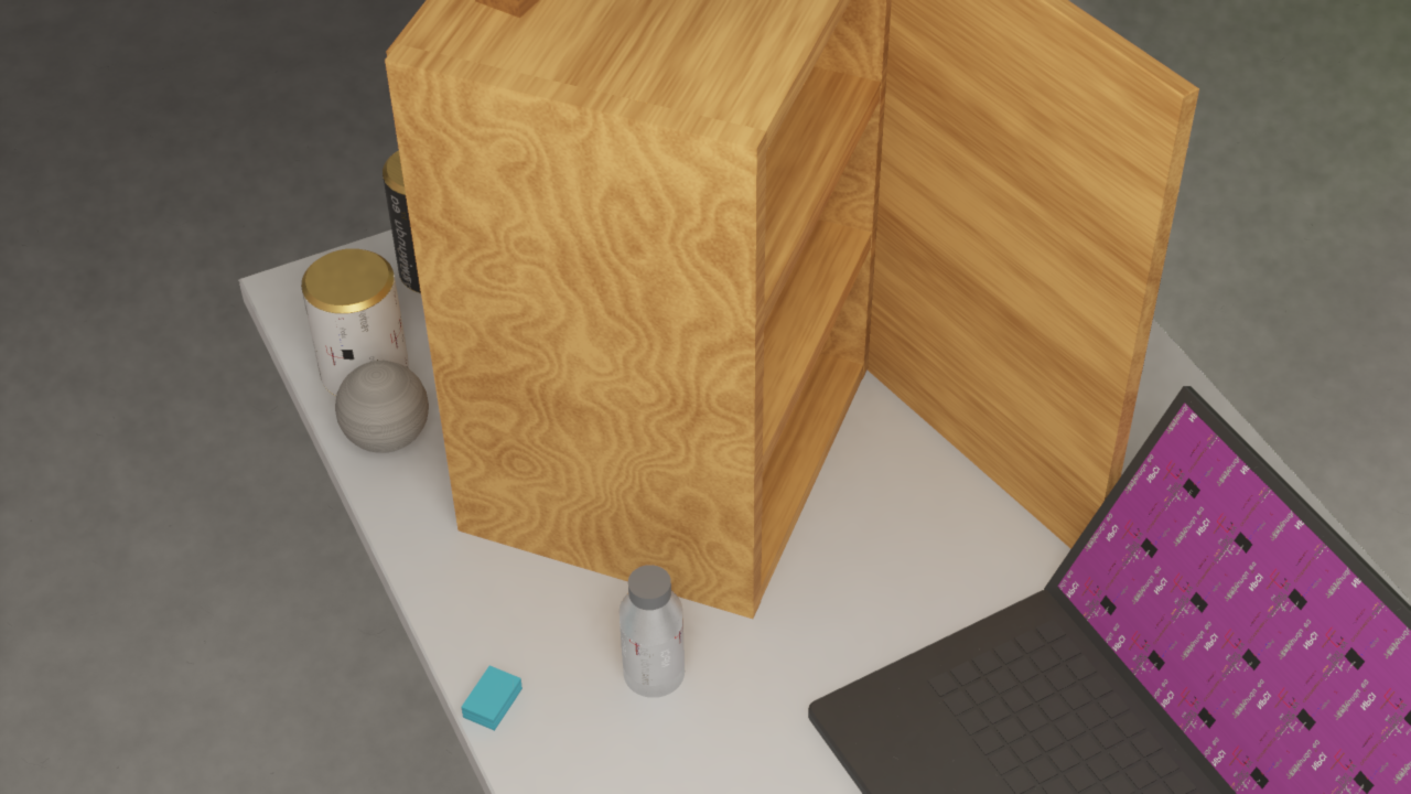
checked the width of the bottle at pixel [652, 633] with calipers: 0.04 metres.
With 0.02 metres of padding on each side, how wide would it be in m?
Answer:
0.08
